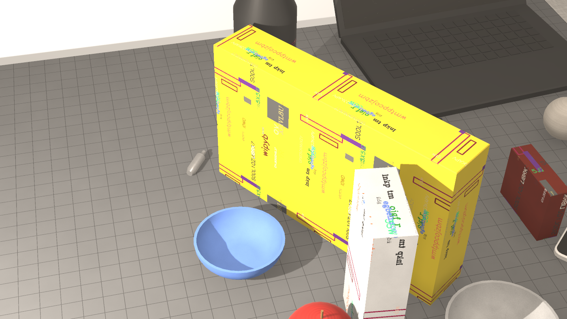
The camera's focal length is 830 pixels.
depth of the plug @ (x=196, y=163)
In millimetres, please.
1037 mm
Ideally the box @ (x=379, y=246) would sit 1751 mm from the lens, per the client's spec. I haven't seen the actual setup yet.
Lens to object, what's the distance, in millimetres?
716 mm
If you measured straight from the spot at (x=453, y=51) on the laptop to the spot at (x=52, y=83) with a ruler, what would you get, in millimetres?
585 mm
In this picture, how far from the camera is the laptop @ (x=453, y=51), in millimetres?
1235 mm
